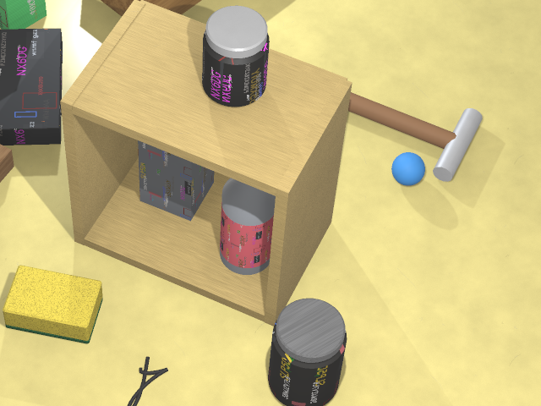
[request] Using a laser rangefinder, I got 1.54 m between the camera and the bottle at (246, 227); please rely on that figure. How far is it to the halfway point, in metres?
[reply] 0.77 m
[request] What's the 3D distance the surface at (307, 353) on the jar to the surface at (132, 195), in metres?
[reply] approx. 0.34 m
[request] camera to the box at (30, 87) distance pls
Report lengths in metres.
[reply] approx. 1.73 m
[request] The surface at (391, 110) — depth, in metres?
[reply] approx. 1.75 m
